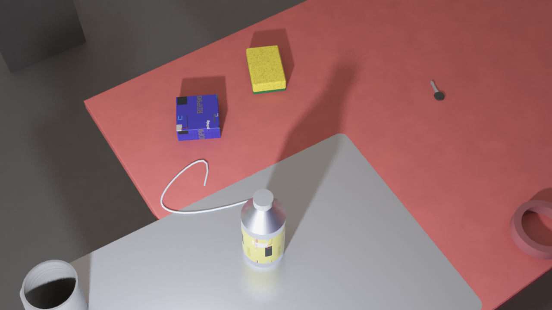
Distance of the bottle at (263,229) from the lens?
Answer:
about 0.94 m
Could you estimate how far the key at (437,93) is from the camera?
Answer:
about 1.25 m
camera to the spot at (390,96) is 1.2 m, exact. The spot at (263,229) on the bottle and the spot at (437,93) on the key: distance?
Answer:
about 0.49 m
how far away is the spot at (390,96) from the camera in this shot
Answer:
1.2 m
